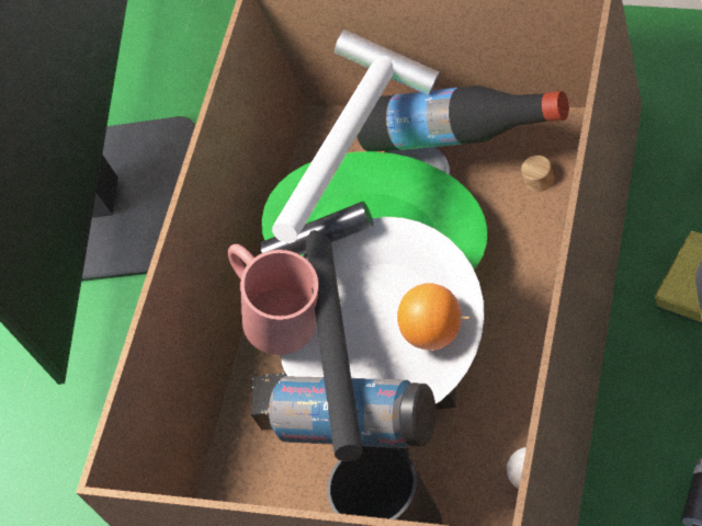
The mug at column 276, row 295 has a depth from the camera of 1.5 m.
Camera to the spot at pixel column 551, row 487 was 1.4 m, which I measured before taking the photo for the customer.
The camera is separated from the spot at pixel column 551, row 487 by 1.4 m.
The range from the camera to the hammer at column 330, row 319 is 1.5 m.
